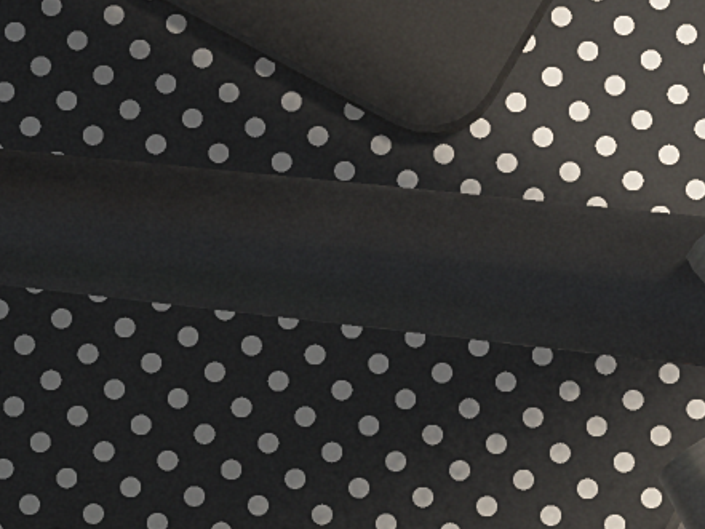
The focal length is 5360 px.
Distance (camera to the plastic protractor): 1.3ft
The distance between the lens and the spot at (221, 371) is 6.2ft.
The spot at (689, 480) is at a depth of 5.7ft.
